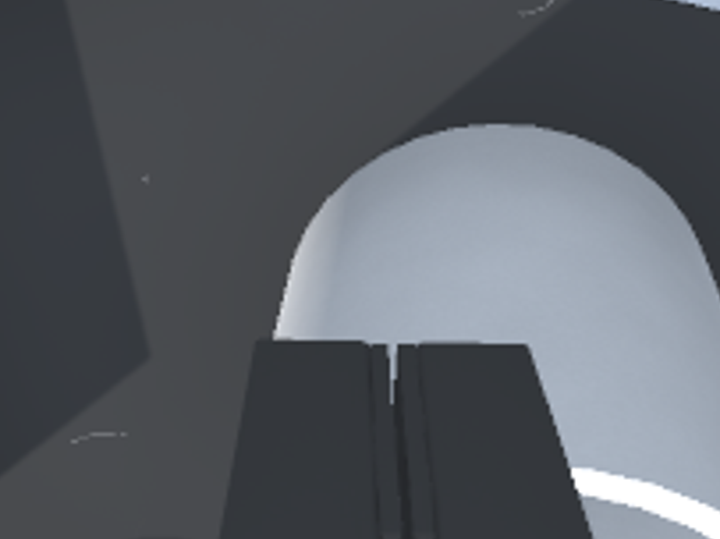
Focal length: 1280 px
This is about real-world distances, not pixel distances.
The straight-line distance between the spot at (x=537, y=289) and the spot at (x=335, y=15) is 6.5cm.
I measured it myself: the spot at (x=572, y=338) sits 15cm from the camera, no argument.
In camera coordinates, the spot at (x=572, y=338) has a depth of 15cm.
